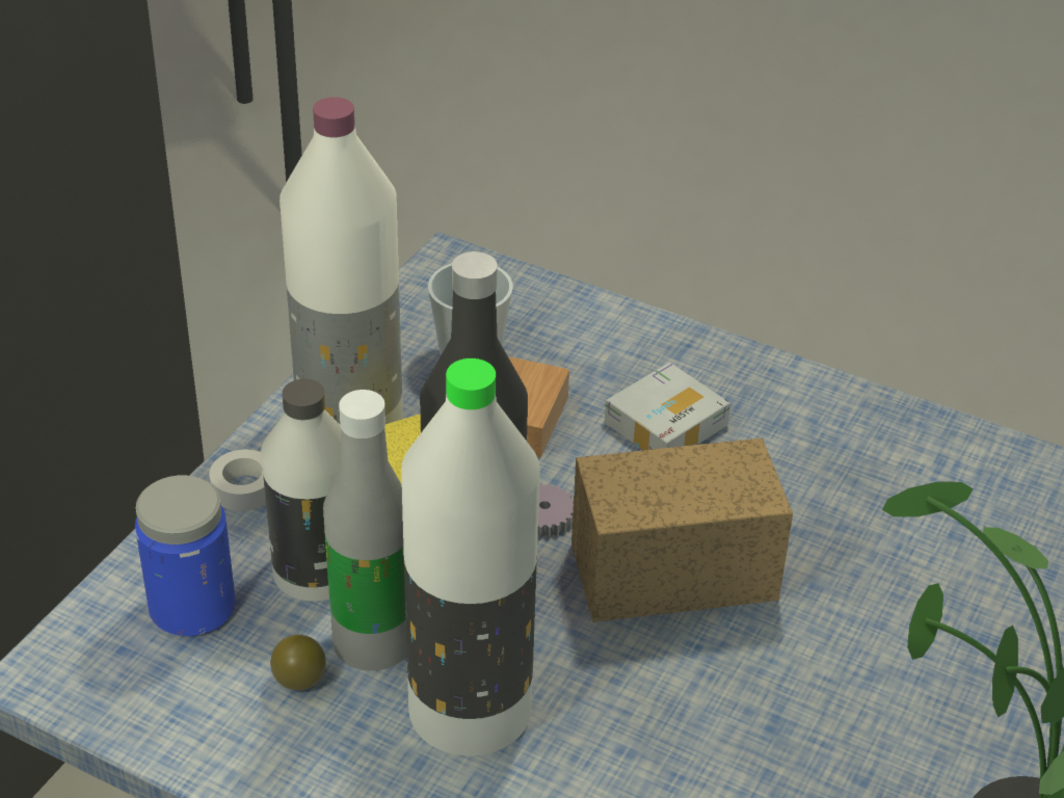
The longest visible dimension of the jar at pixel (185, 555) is 0.12 metres.
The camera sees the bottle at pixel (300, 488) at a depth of 1.33 metres.
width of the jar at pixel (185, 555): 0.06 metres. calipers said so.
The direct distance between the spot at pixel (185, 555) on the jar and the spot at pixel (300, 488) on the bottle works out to 0.09 metres.
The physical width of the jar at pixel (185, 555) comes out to 0.06 metres.
